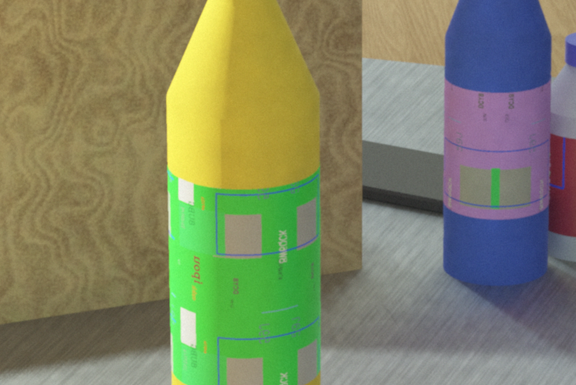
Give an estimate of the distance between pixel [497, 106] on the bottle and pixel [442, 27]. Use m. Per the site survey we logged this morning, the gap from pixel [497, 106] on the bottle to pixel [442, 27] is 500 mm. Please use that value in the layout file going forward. 0.5
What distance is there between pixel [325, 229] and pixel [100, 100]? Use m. 0.16
